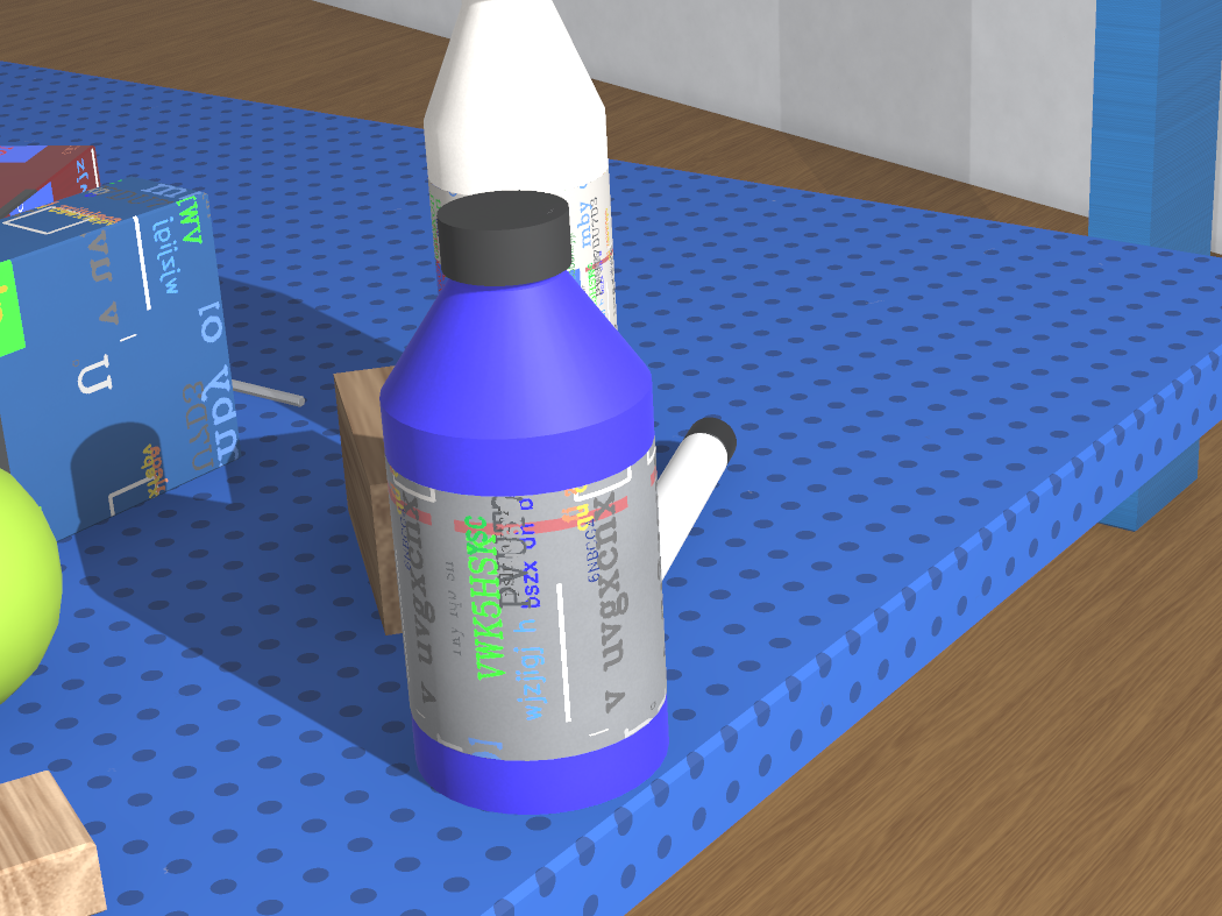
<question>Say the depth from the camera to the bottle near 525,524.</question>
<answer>51 cm</answer>
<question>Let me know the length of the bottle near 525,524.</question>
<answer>15 cm</answer>
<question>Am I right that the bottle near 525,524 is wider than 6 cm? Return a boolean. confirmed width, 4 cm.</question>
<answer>false</answer>
